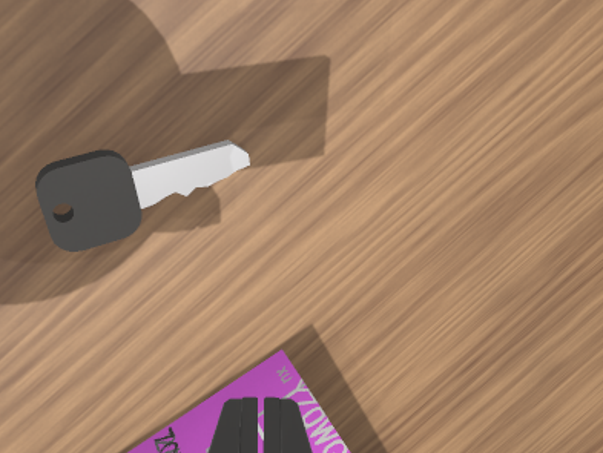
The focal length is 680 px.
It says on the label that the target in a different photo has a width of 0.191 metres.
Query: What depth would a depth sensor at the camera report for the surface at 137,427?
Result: 0.164 metres
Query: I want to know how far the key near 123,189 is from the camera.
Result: 0.132 metres
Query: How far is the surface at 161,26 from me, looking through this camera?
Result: 0.126 metres
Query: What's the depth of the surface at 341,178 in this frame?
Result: 0.157 metres
